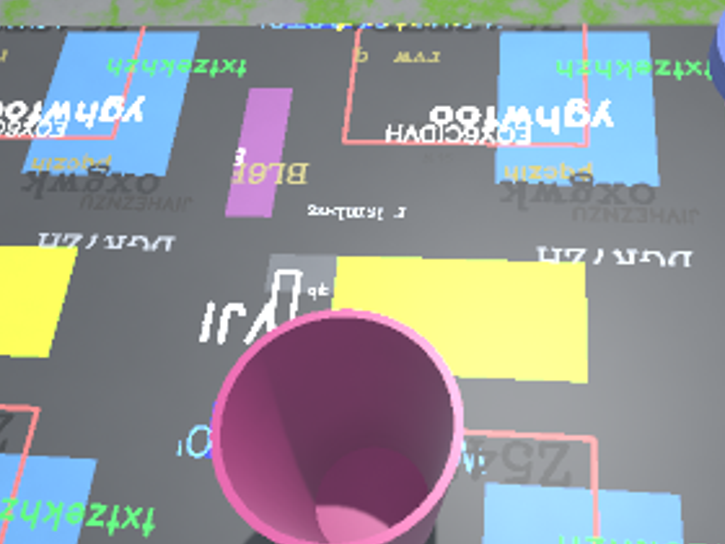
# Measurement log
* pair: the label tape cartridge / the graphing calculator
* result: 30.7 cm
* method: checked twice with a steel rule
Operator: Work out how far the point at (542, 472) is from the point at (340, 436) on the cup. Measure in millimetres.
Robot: 87 mm
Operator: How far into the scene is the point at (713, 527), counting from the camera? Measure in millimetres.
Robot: 318 mm
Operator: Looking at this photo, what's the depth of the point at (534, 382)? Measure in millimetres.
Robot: 356 mm
